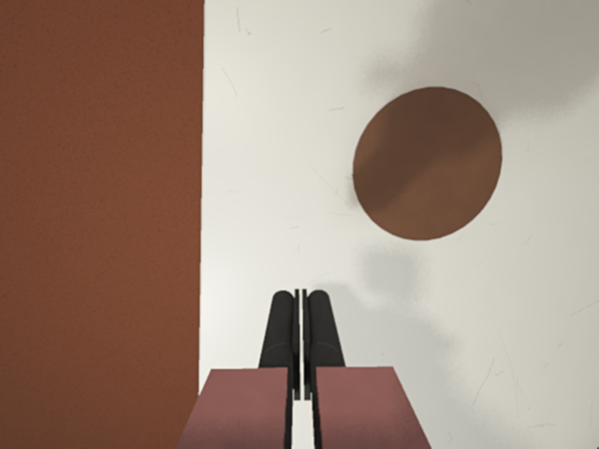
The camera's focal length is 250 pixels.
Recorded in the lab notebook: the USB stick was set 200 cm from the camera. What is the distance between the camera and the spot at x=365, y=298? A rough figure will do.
19 cm
